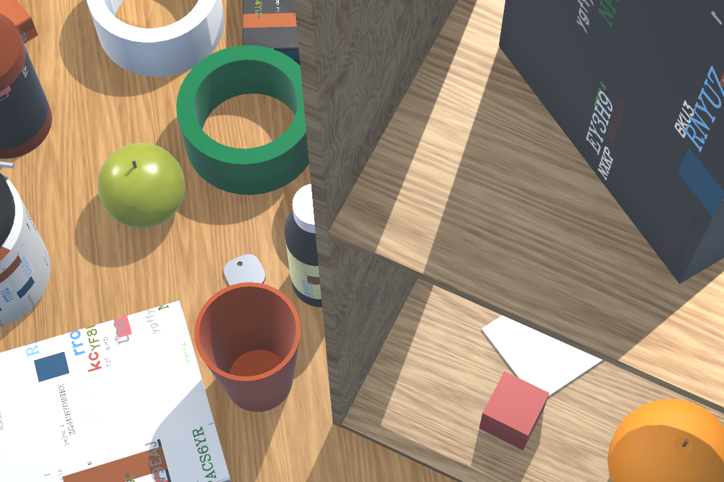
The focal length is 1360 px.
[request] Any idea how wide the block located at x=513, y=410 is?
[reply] 3.5 cm
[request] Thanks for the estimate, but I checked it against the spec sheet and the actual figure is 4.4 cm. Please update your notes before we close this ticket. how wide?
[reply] 4.4 cm
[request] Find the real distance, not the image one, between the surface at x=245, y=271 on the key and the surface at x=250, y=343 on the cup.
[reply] 8 cm
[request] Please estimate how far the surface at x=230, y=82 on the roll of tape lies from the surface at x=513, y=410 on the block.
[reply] 43 cm
